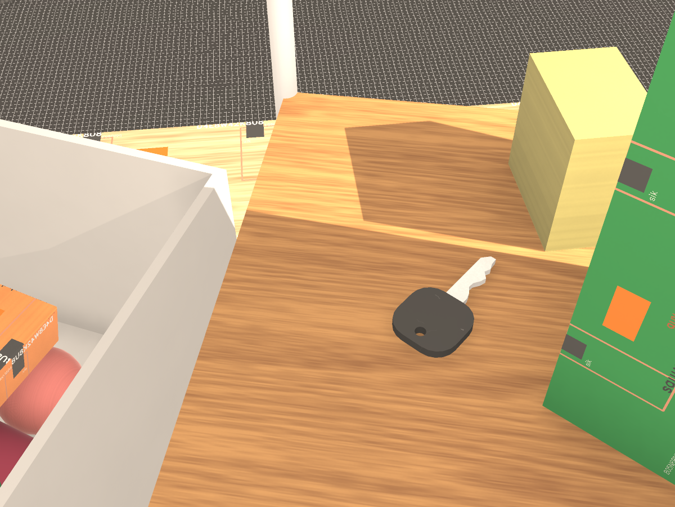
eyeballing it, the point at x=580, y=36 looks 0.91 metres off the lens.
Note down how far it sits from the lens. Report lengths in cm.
234.7 cm
